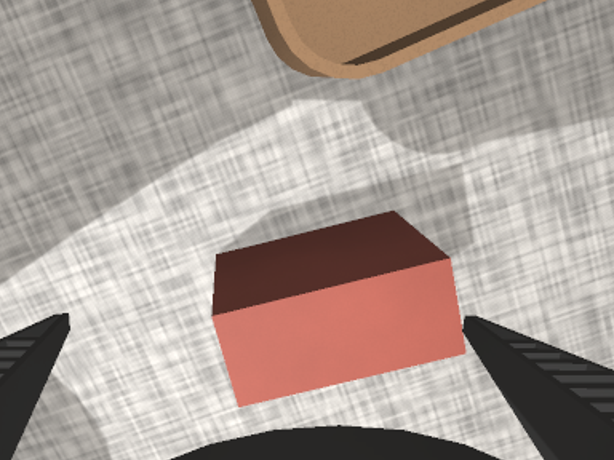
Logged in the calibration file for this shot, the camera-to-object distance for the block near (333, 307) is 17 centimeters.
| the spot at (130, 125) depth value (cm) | 19.4 |
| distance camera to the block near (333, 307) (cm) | 17 |
